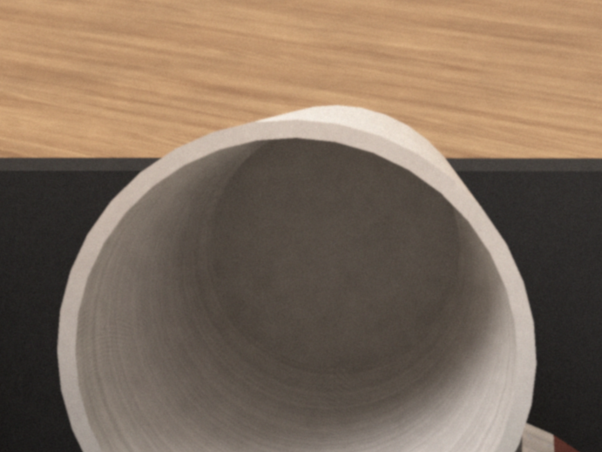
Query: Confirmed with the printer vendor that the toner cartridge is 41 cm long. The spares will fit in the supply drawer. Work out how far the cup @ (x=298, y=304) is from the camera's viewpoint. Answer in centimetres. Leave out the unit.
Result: 52.9
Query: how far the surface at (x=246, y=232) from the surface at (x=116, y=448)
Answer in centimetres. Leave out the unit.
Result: 8.9
